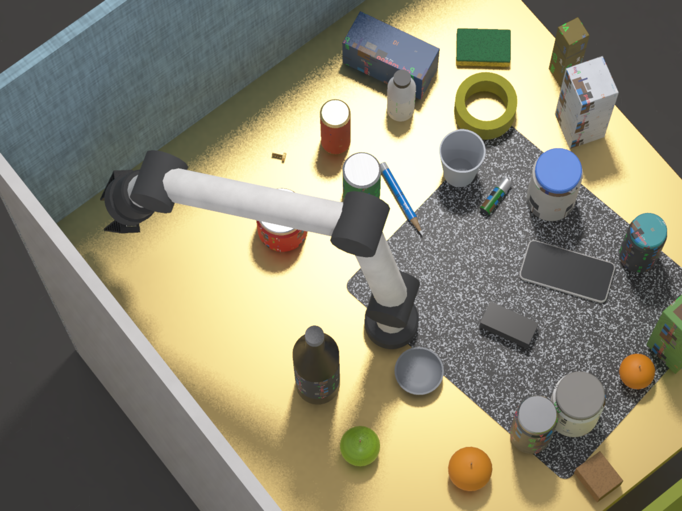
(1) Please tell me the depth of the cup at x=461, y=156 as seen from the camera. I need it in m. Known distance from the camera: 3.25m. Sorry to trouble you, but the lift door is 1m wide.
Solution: 3.25m
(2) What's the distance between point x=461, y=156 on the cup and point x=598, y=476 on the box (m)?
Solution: 0.56m
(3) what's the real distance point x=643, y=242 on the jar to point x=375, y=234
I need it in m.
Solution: 0.53m
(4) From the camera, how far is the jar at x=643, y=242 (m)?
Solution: 3.08m
